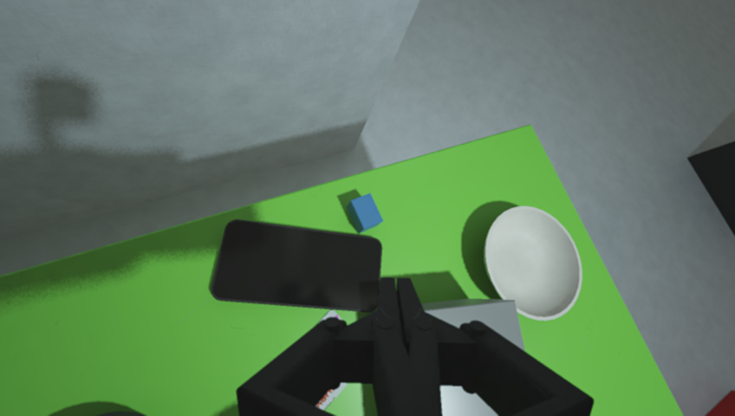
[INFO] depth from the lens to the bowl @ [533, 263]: 32.4 centimetres
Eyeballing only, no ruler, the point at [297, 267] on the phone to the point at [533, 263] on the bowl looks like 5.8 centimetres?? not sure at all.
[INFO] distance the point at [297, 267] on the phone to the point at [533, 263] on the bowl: 25.2 centimetres
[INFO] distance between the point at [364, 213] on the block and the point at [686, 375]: 166.3 centimetres
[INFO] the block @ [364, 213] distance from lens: 27.2 centimetres
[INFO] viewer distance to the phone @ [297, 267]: 25.9 centimetres
